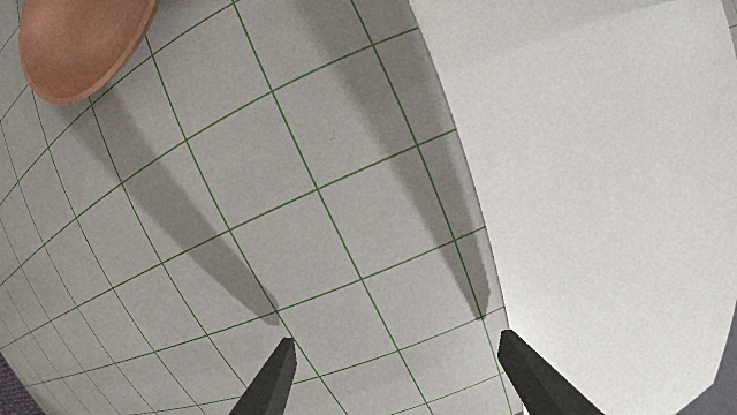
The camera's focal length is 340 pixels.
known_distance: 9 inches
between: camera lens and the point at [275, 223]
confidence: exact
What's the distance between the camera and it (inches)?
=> 9 inches
